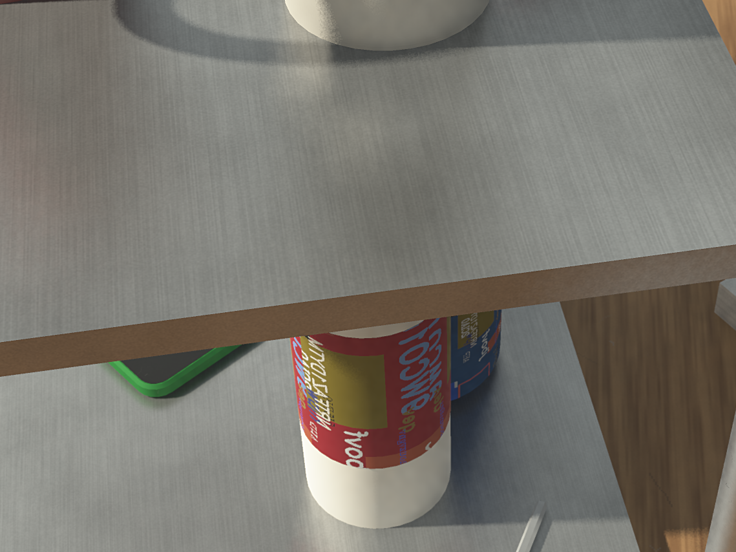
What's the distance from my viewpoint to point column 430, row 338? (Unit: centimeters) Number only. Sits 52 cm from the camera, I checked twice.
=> 52
